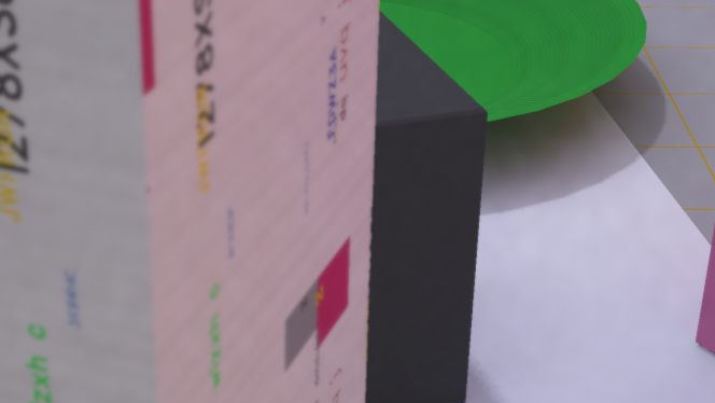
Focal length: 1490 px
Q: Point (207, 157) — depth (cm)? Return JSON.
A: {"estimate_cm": 14.8}
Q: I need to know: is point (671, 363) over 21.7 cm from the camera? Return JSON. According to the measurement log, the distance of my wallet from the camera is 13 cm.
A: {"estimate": true}
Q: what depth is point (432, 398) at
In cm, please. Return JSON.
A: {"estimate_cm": 29.8}
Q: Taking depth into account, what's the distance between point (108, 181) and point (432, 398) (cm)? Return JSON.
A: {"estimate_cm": 17}
